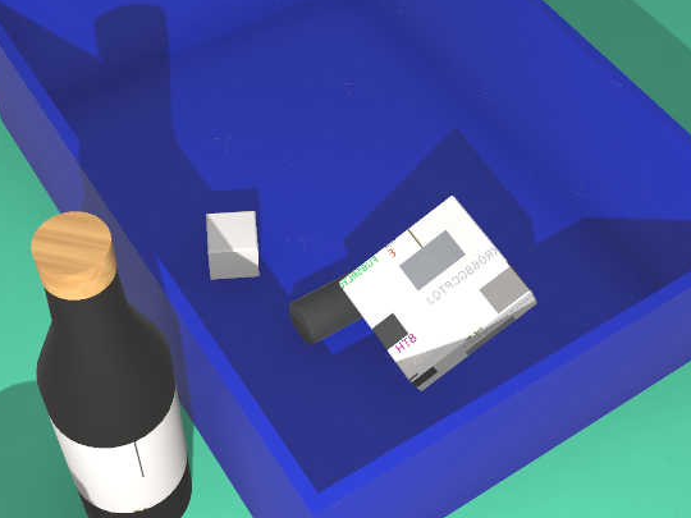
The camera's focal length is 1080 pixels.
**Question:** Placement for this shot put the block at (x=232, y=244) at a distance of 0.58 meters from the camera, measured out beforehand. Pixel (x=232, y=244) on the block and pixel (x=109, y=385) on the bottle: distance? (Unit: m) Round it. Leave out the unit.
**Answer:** 0.19

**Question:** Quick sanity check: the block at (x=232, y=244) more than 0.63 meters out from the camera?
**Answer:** no

